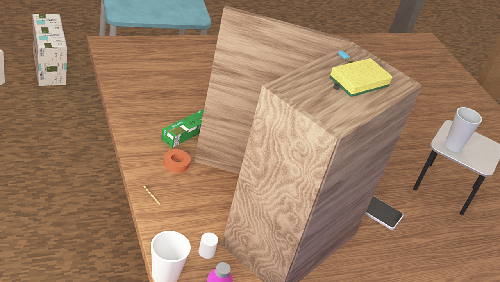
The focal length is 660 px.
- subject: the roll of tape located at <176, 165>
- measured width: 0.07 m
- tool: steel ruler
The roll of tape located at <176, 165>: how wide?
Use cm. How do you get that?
Real size = 7.0 cm (given)
Answer: 7.0 cm
